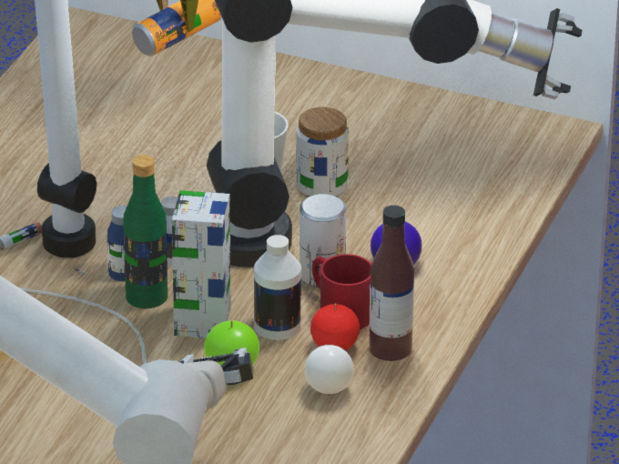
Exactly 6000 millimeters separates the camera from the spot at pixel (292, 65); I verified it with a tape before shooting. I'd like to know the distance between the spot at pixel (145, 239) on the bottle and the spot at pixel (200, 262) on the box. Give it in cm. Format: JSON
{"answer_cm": 12}

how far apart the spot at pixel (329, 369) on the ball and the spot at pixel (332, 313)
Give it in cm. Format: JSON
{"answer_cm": 13}

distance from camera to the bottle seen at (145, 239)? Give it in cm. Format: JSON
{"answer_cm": 534}

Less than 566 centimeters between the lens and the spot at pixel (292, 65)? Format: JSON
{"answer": false}

